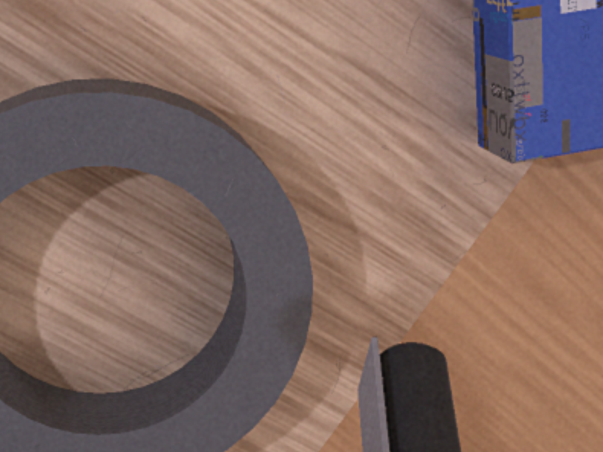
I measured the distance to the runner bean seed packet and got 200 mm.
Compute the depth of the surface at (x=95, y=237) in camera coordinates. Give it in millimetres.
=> Close to 244 mm.
